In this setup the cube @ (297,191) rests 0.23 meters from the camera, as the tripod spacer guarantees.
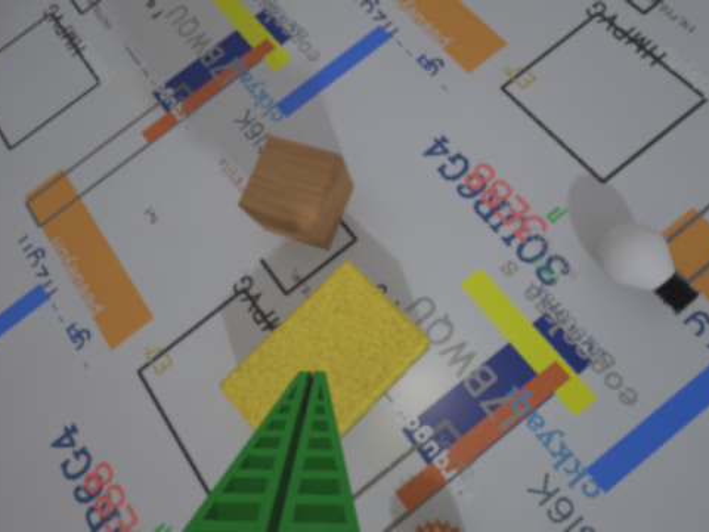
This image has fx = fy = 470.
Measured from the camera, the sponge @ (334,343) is 0.217 meters away.
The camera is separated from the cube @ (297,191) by 0.23 meters.
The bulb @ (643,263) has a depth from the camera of 0.207 meters.
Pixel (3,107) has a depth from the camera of 0.329 meters.
